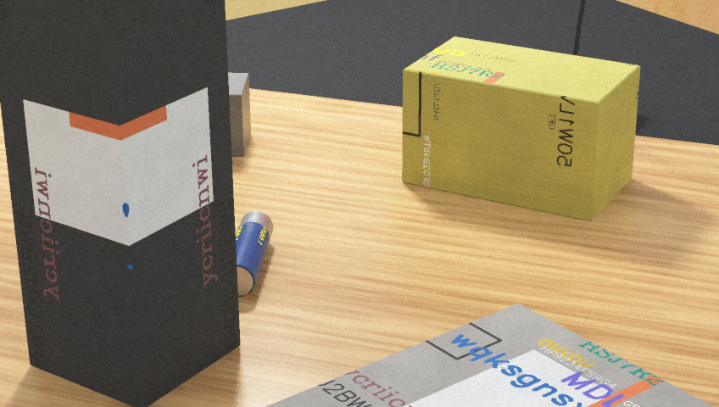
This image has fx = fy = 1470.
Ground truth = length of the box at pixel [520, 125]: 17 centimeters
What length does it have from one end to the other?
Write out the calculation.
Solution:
Real size = 17.0 cm (your figure)
So the length is 17.0 cm.
